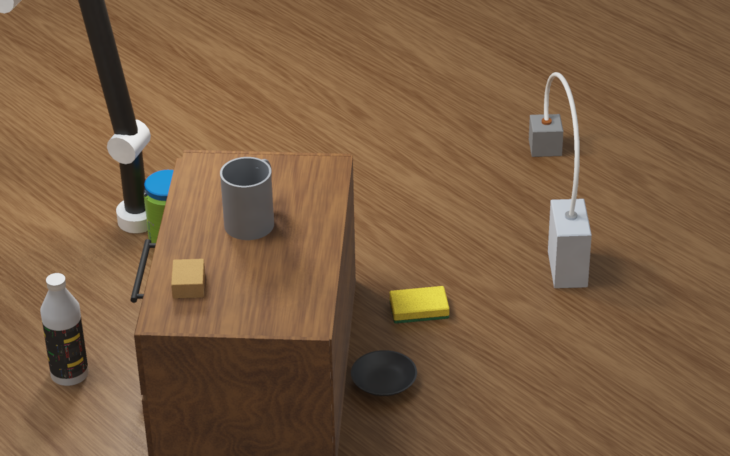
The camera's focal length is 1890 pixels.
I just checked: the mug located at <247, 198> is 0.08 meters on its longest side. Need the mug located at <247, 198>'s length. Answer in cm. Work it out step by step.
True size = 8.0 cm (your figure)
So the length is 8.0 cm.
